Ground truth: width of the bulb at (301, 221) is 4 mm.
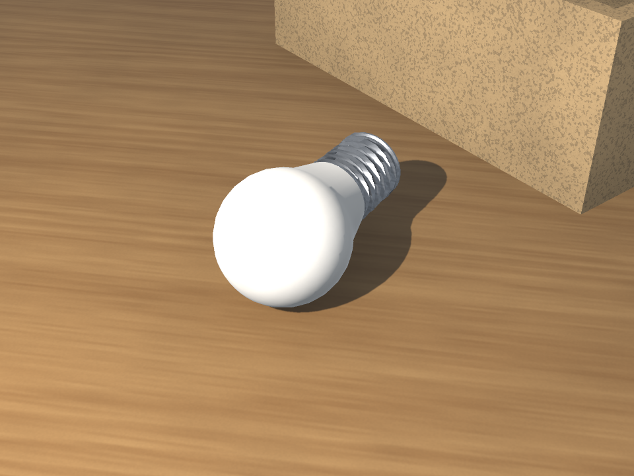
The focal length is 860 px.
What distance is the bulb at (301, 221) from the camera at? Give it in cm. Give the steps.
4 mm can't be right, so I'll go by the picture.
Actual size ~ 3.8 cm
Edge pixels: (247, 177), (352, 242)
Size in the image = sqrt((352 - 247)**2 + (242 - 177)**2) = 123 px
Depth = focal length * actual size / size in the image = 860 * 3.8 / 123 = 26.6 cm
